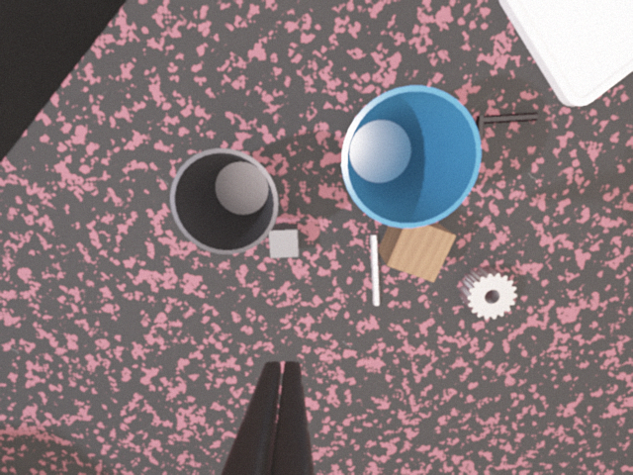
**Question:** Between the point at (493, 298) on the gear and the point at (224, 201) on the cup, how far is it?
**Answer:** approx 26.2 cm

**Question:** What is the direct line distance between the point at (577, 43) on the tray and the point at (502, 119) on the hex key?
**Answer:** It comes to 8.1 cm.

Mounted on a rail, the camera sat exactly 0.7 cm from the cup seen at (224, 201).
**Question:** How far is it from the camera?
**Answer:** About 34.3 cm, going by the photo. Is 0.7 cm a typo?

